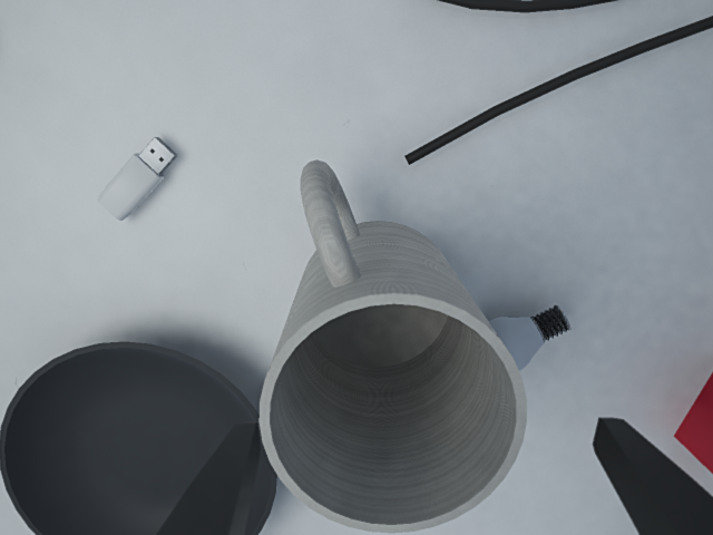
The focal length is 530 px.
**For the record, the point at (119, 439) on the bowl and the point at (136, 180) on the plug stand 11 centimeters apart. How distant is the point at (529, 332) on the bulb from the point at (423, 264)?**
7.2 centimeters

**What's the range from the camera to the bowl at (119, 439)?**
22.1 centimeters

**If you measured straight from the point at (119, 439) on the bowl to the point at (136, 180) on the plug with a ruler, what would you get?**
11 centimeters

